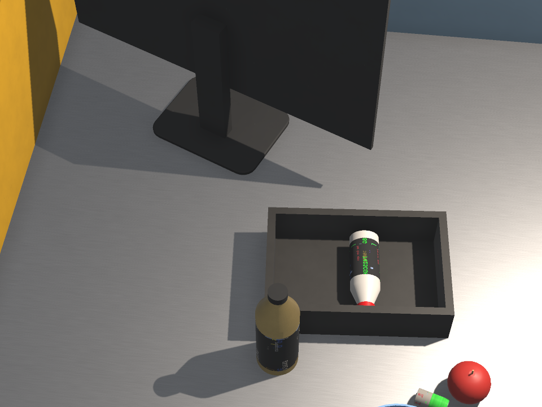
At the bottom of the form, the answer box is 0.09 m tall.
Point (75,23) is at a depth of 2.14 m.
